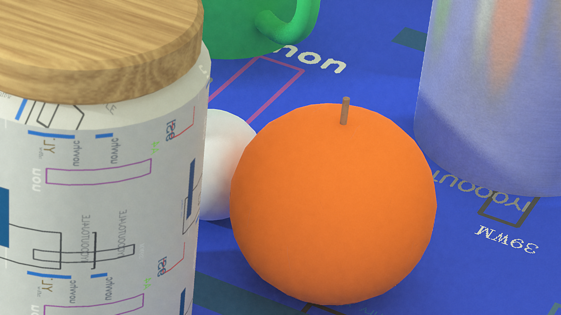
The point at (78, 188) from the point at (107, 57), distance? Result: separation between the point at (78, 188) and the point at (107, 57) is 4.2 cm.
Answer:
4.2 cm
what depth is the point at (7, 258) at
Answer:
49.8 cm
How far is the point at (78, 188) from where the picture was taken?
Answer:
48 cm
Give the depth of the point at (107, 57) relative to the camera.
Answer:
46.6 cm
